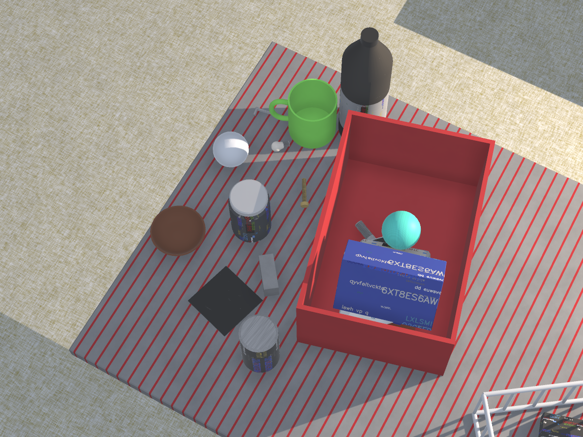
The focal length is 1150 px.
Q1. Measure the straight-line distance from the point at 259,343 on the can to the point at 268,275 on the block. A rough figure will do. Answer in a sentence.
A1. I get 0.2 m.

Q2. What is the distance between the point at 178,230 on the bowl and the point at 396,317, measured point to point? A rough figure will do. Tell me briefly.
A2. approx 0.5 m

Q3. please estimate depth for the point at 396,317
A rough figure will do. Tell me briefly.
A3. Looks like 1.9 m.

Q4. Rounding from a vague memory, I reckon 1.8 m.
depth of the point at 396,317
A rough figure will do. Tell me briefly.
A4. Roughly 1.9 m from the viewpoint.

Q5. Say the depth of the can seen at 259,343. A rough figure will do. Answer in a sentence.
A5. It's 1.9 m away.

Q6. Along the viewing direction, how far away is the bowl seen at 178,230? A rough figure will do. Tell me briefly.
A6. 2.1 m from the camera.

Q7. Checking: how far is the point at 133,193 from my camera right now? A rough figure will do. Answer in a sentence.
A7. The camera is 2.9 m from the point at 133,193.

